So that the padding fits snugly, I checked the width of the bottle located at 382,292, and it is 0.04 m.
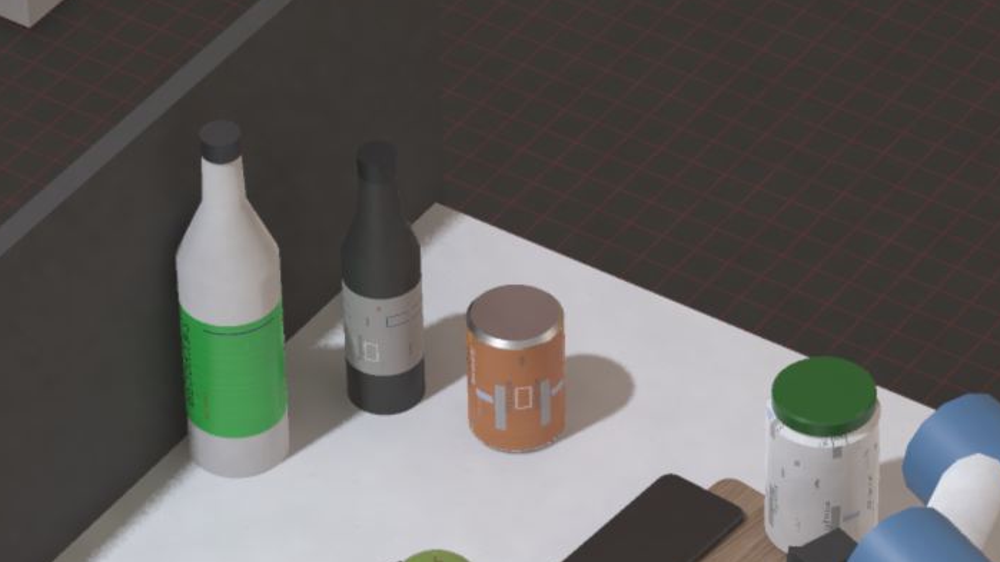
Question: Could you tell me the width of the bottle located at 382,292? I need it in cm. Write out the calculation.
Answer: Physical size ≈ 4.0 cm, as given
So the width is 4.0 cm.
